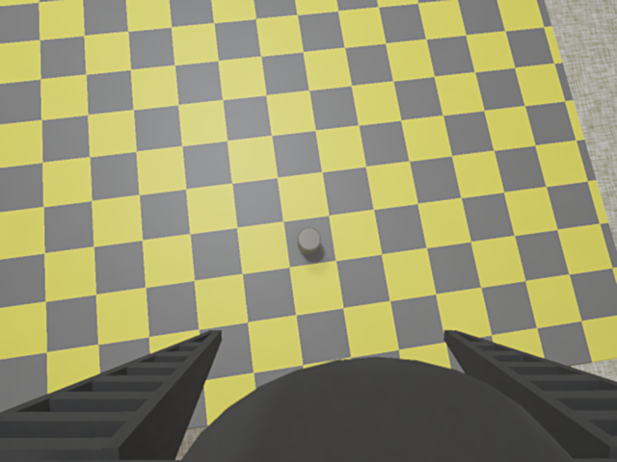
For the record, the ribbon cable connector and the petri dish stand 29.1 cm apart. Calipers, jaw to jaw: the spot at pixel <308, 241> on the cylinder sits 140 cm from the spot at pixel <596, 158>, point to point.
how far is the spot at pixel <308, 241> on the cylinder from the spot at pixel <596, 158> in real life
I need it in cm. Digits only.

140

